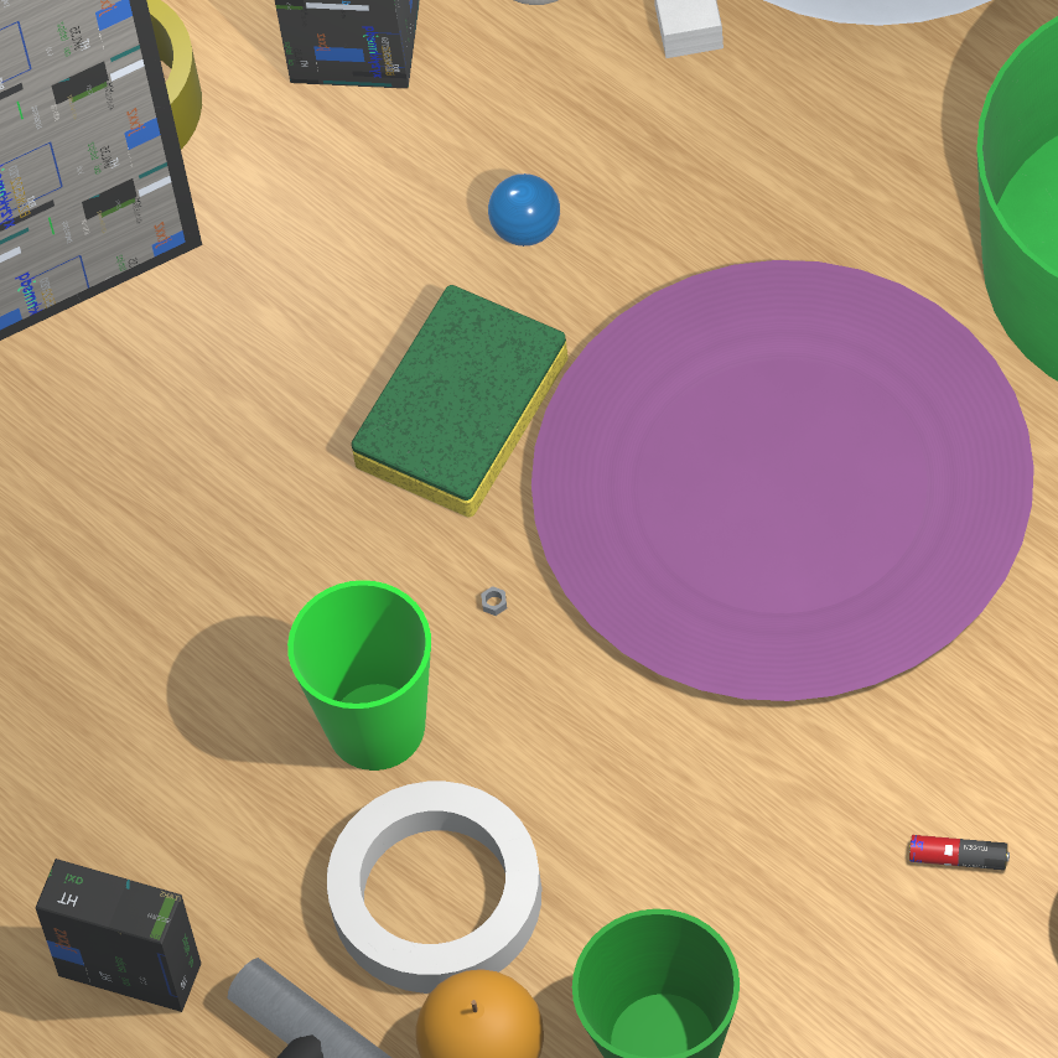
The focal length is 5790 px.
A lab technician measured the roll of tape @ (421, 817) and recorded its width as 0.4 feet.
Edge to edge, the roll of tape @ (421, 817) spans 0.4 feet.
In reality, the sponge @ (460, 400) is 0.3 feet wide.
